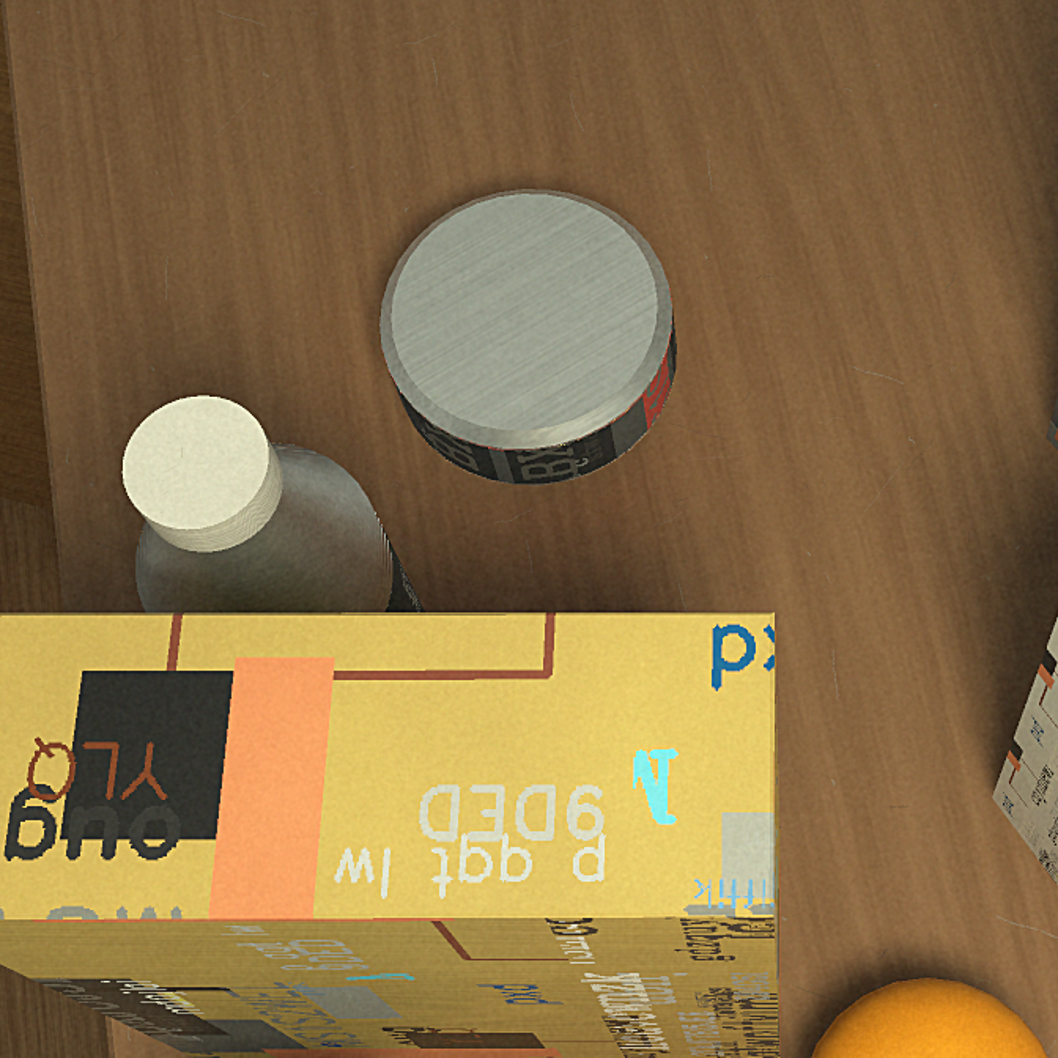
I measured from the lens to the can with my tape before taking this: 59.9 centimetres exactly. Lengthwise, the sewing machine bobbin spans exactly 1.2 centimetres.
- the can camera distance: 59.9 centimetres
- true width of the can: 8.3 centimetres
